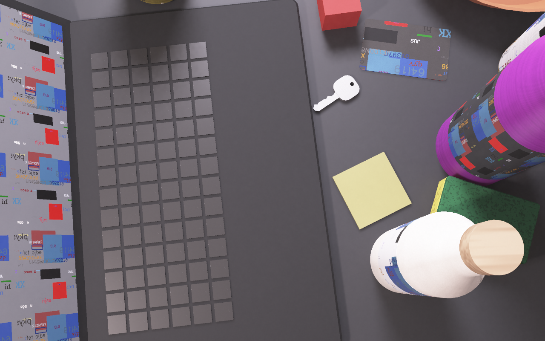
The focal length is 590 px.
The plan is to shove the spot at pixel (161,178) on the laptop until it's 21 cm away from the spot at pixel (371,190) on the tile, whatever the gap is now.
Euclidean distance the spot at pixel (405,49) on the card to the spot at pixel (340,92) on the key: 8 cm.
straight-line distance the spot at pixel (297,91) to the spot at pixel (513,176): 22.1 cm.
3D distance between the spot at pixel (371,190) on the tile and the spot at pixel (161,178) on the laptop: 19.8 cm.
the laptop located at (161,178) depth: 54.9 cm.
